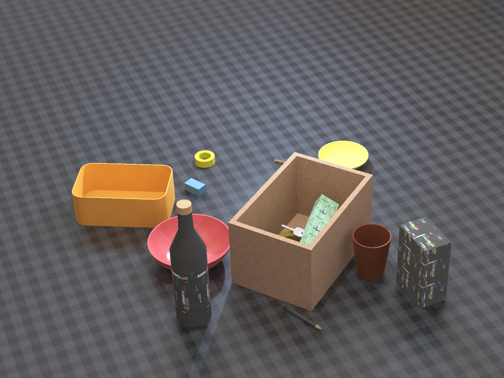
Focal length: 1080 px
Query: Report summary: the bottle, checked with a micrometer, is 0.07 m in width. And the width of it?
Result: Using the given value, 0.07 m.
